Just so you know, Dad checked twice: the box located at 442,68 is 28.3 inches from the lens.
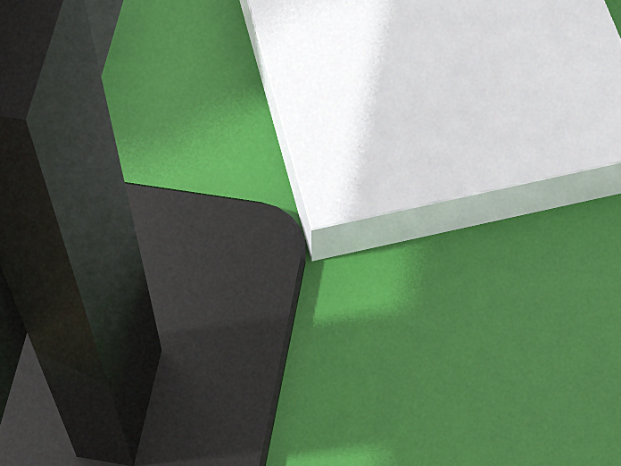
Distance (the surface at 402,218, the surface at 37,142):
11.4 inches.
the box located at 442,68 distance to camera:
28.3 inches.
